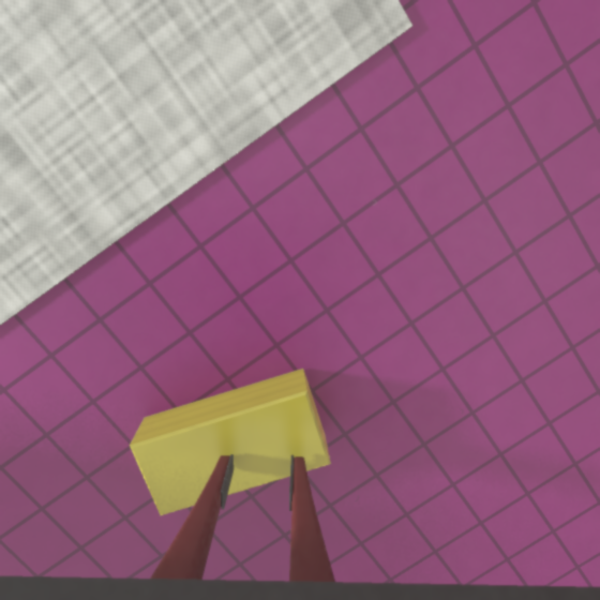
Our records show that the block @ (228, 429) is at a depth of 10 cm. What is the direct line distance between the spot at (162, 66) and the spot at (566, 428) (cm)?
12

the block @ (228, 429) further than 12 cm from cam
no

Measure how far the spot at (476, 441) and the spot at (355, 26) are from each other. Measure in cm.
9

